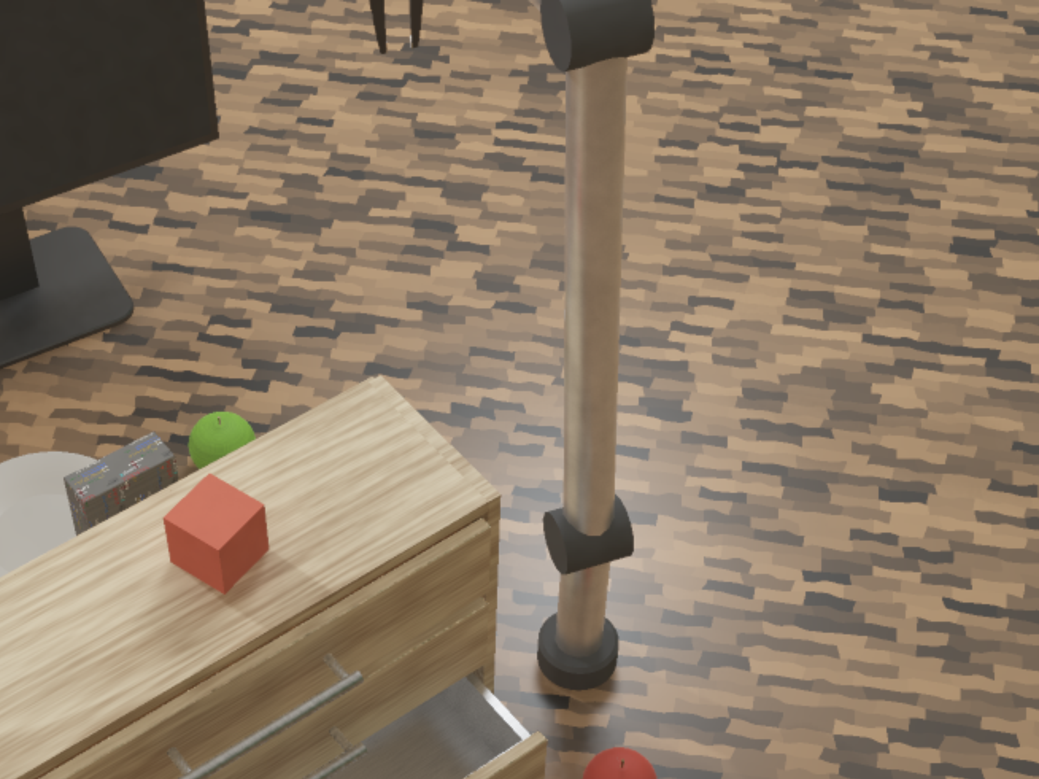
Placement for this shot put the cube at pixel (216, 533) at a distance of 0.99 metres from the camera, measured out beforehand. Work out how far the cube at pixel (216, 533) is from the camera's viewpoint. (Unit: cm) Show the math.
Distance = 99.0 cm (as stated)
No estimate is needed, so the answer is 99.0 cm.
